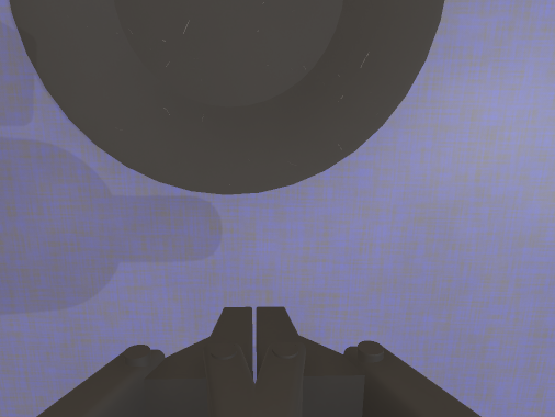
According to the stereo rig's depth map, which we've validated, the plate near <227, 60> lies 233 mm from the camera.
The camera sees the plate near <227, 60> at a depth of 233 mm.
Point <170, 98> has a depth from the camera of 235 mm.
